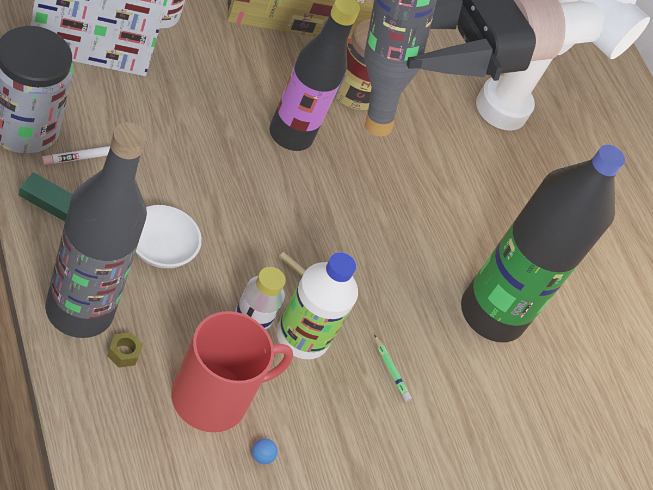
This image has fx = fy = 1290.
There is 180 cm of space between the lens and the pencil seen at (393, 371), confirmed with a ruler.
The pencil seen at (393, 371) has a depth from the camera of 180 cm.
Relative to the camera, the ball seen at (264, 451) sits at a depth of 164.1 cm.
